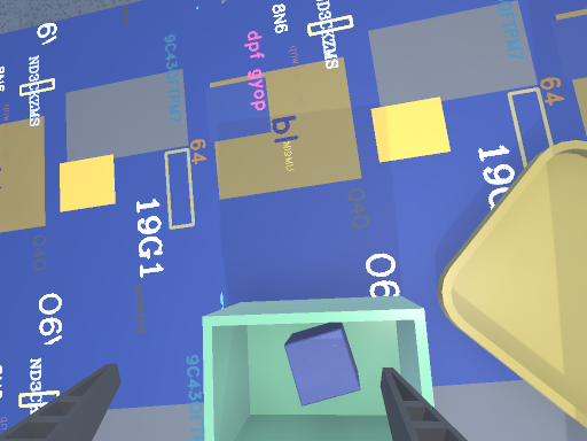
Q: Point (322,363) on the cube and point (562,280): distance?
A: 187 millimeters
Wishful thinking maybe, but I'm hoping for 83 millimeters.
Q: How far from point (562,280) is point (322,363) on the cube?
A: 187 millimeters
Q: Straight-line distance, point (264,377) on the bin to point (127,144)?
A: 243 millimeters
